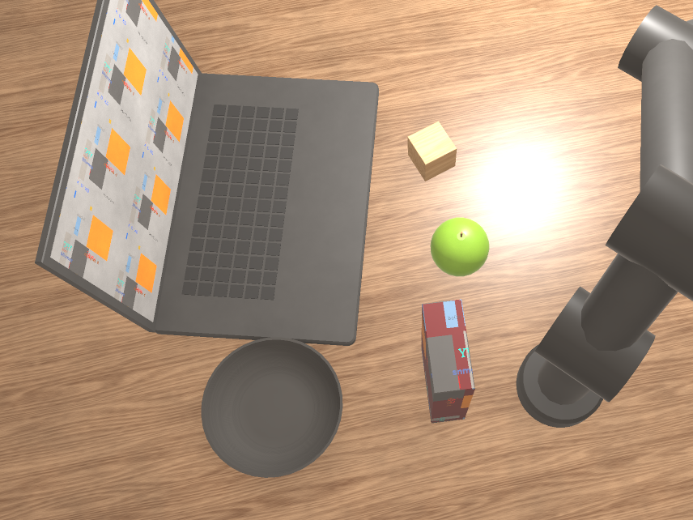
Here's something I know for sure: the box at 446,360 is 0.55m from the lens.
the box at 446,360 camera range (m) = 0.55
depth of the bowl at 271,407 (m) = 0.67
